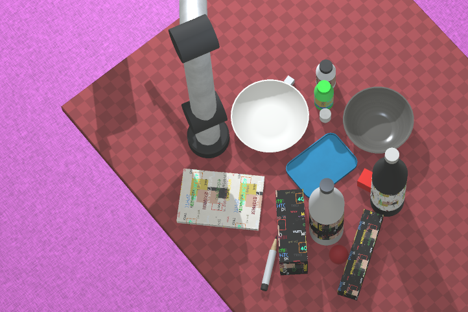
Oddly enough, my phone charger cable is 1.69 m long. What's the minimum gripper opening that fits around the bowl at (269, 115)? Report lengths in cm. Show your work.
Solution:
Depth ≈ 414.6 cm
Opposite edges: (231, 115), (308, 115)
Size in the image = 308 − 231 = 77 px
Focal length ≈ 1830 px
Actual size = depth × size in the image / focal length = 414.6 × 77 / 1830 = 17.4 cm
